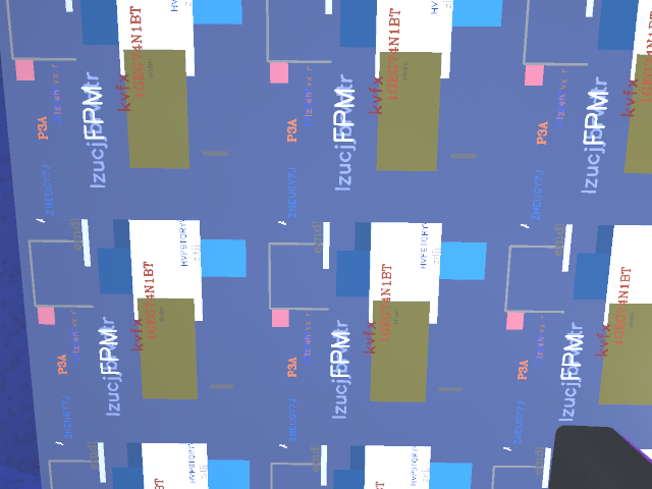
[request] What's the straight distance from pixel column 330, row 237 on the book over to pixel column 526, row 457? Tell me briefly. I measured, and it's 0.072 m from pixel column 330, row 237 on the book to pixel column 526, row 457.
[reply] Straight line: 0.072 m.
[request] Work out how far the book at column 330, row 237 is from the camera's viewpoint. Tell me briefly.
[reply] Depth: 0.1 m.
